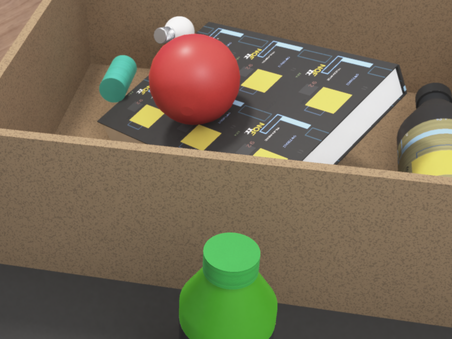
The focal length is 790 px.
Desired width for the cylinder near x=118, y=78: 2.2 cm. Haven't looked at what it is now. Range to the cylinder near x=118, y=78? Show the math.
Physical span ≈ 2.3 cm
Edge pixels: (106, 73), (130, 84)
Apparent span = √((130 - 106)² + (84 - 73)²) = 26 px
Depth = focal length × physical span / apparent span = 790 × 2.3 / 26 = 69.9 cm
